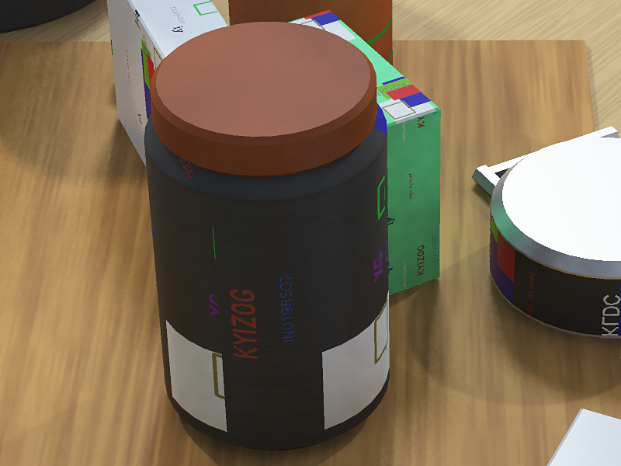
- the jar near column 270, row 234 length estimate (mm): 142
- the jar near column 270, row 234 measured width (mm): 76
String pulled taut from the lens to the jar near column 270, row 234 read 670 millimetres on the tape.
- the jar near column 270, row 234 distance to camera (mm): 670
